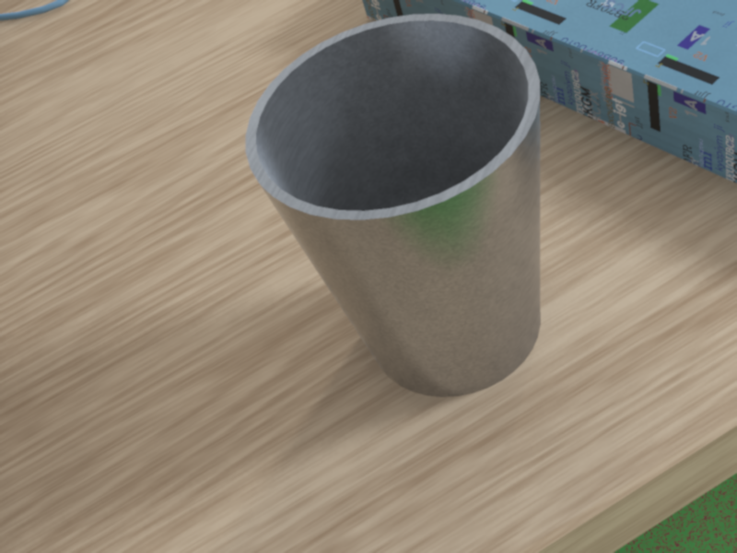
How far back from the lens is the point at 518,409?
~33.8 centimeters.
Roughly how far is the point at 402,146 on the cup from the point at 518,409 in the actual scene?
~8.8 centimeters.
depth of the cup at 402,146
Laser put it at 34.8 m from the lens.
About 34.8 centimeters, going by the photo. Is 34.8 m a typo?
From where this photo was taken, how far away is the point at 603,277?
~36.3 centimeters.
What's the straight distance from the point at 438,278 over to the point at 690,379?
~9 centimeters.
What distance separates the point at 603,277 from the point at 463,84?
~8.2 centimeters.
